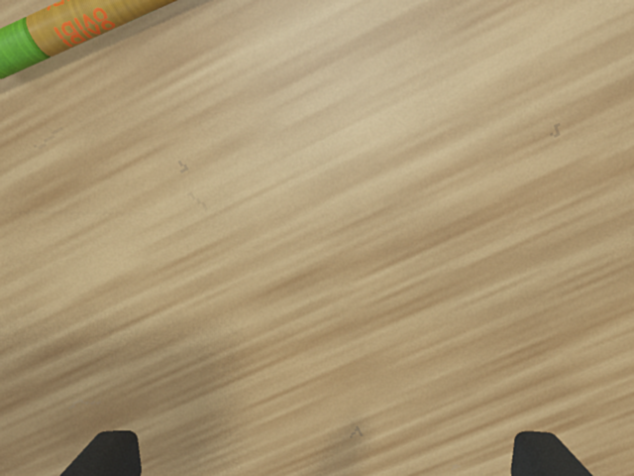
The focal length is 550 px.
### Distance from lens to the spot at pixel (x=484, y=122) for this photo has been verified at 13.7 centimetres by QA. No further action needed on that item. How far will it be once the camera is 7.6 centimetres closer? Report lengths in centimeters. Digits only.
6.1

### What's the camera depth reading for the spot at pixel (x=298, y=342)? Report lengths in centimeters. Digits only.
15.5

